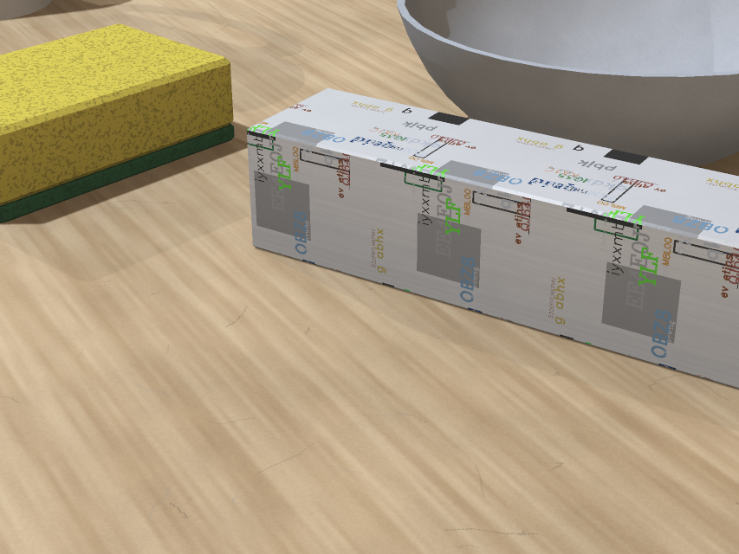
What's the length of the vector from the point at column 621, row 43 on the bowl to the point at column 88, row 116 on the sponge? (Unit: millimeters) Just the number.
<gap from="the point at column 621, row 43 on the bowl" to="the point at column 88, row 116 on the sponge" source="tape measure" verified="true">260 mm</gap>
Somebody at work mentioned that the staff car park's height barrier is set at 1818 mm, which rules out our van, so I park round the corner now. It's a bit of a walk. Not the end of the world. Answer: 260
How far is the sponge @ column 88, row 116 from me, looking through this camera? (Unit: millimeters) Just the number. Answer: 510
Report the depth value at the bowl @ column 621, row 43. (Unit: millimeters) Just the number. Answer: 623
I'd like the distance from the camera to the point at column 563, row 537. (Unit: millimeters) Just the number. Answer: 330
